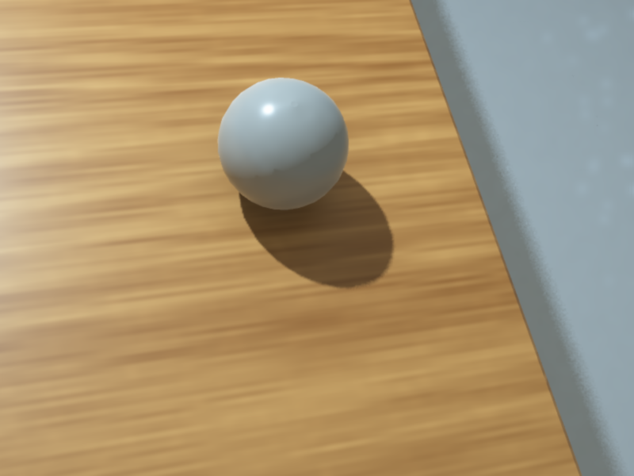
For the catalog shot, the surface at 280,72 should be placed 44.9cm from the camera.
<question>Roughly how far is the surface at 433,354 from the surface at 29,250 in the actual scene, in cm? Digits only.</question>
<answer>13.3</answer>
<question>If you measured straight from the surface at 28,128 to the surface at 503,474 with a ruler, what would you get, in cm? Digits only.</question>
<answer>19.2</answer>
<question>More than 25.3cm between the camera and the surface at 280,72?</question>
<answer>Yes.</answer>
